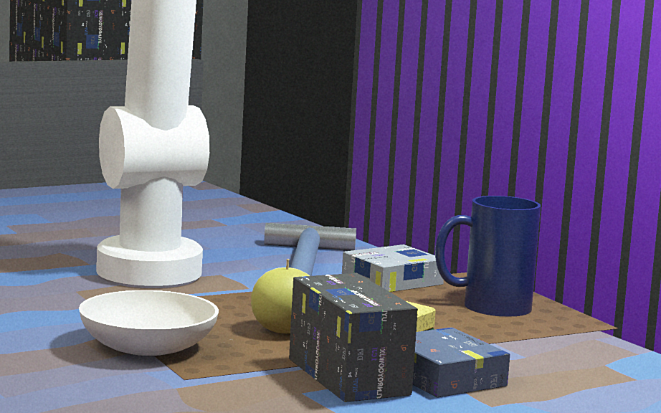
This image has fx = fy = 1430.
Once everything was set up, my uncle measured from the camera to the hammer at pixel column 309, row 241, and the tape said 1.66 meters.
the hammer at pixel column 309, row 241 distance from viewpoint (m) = 1.66
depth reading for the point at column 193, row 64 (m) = 2.1
